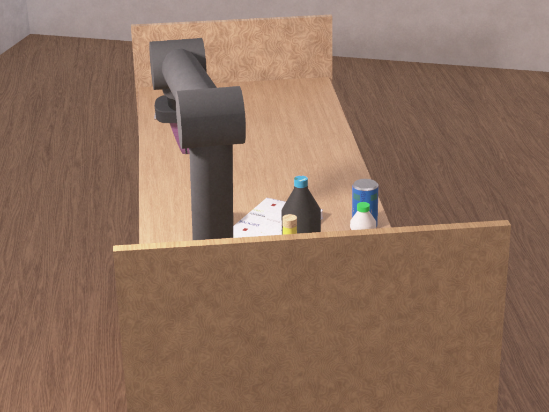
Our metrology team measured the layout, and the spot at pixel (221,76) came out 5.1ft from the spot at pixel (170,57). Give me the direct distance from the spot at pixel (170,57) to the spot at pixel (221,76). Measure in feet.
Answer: 5.1ft
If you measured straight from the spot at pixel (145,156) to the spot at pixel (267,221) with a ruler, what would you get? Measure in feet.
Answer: 2.1ft
